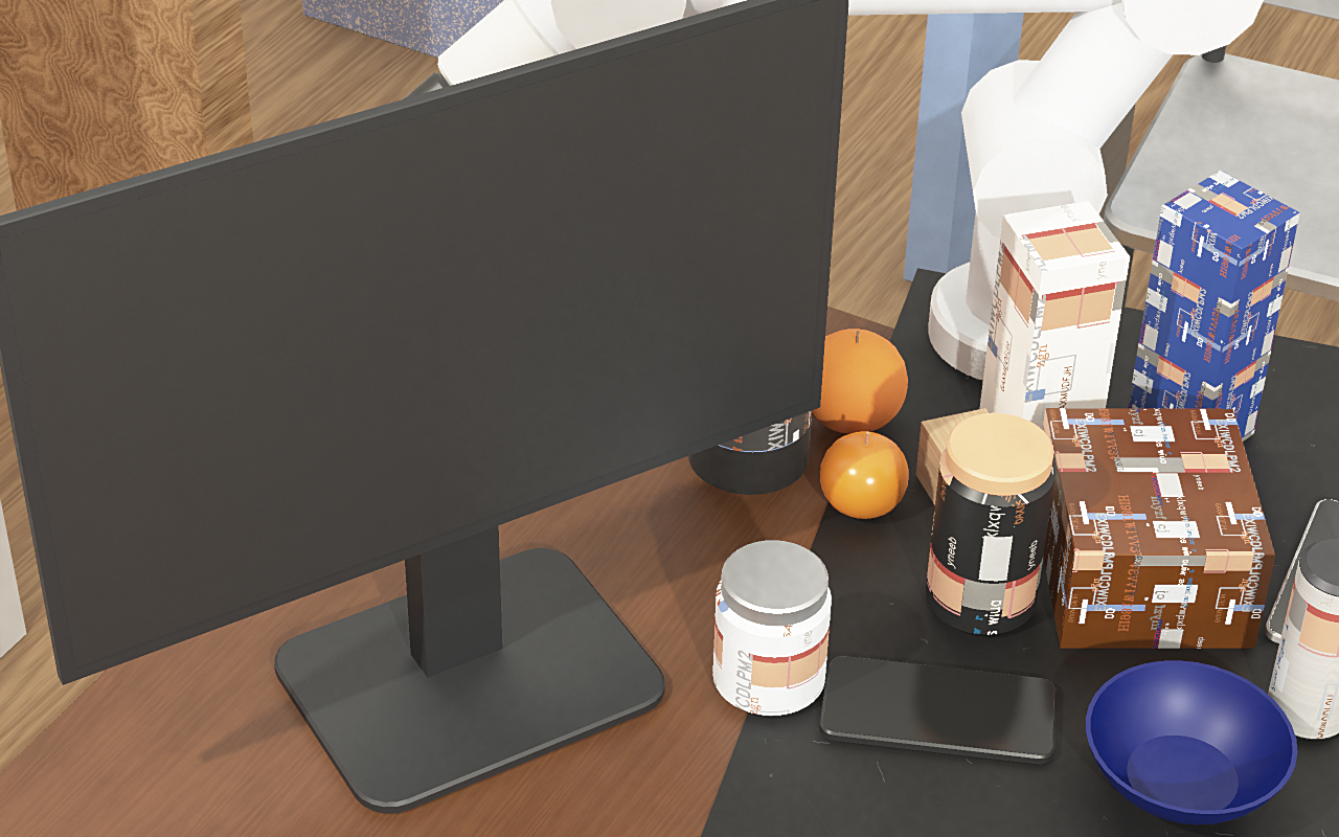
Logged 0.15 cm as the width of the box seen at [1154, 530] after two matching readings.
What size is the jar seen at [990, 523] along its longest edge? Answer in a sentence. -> It's about 0.15 m long.
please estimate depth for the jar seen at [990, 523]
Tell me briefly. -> Around 1.68 m.
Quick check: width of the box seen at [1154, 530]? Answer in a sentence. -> Roughly 0.15 m. The 0.15 cm figure must have the wrong number or unit.
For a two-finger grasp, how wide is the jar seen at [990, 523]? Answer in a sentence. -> I'd estimate 0.07 m.
